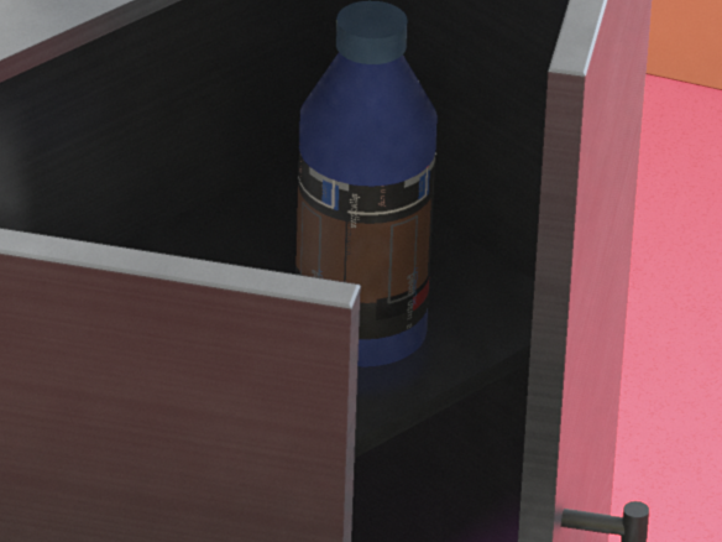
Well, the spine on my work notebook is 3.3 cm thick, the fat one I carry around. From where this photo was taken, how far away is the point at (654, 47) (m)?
3.77 m.
